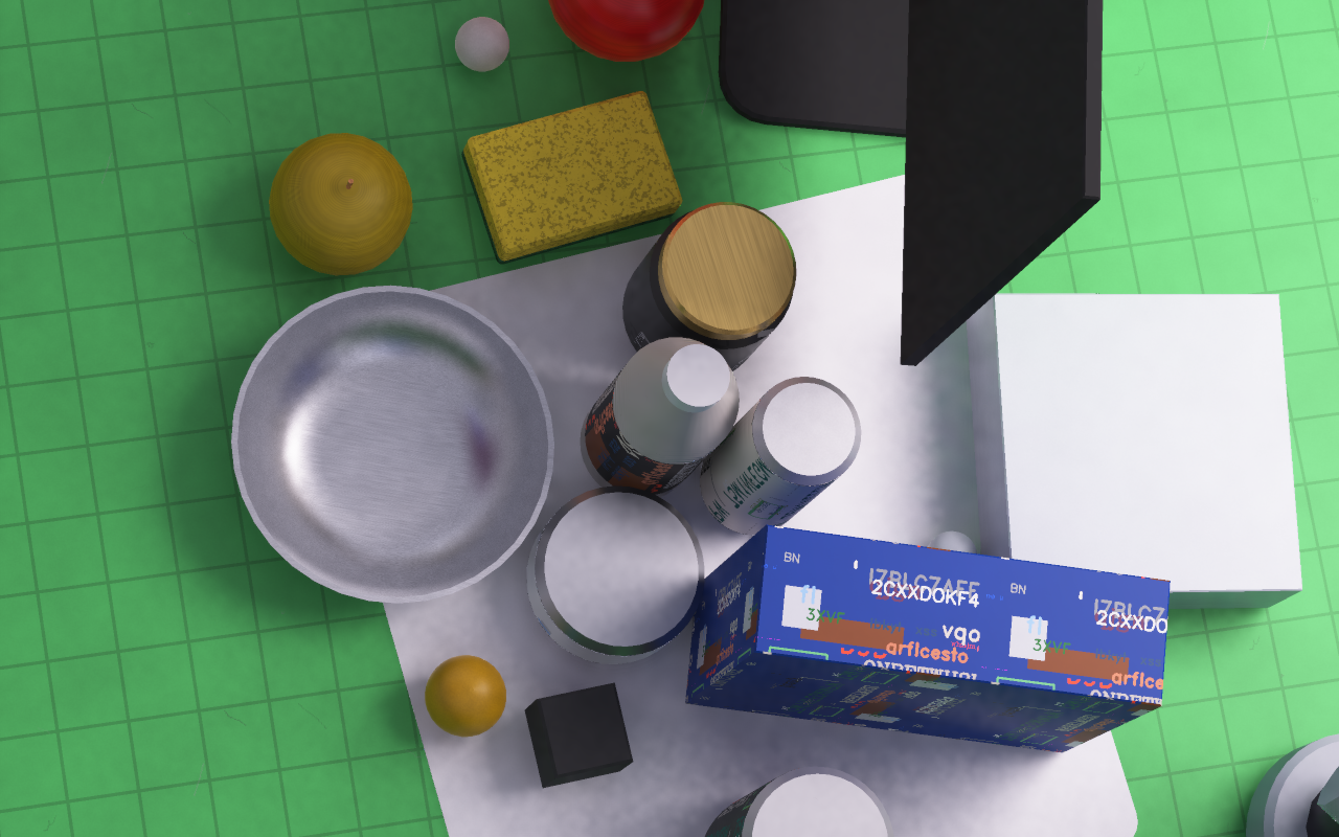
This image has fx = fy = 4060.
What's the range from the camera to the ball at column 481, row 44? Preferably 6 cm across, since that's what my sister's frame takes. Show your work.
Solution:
Real size ≈ 2.7 cm
Endpoints: (455, 43), (508, 43)
Apparent size = 508 - 455 = 53 px
Depth = focal length · real size / apparent size = 4060 · 2.7 / 53 = 206.8 cm
